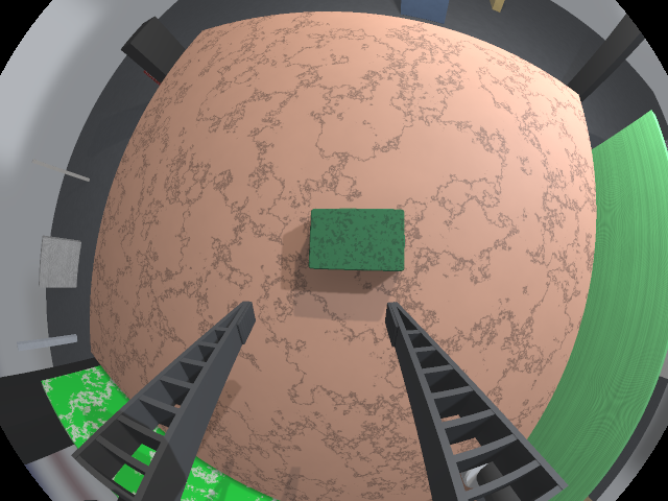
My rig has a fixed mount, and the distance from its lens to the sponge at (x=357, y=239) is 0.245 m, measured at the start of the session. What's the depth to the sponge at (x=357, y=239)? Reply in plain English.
The distance between the lens and the sponge at (x=357, y=239) is 0.245 m.
